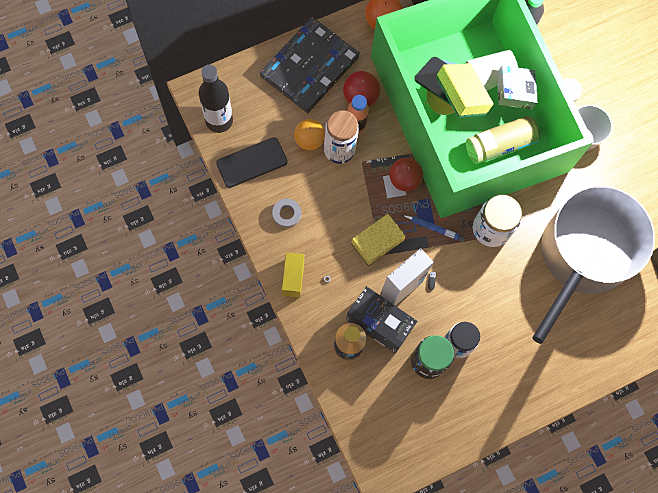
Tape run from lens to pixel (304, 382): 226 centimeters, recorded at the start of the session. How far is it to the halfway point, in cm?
That would be 113 centimetres.

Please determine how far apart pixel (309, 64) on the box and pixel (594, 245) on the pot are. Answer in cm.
Straight line: 64 centimetres.

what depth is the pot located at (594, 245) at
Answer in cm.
That's 173 centimetres.

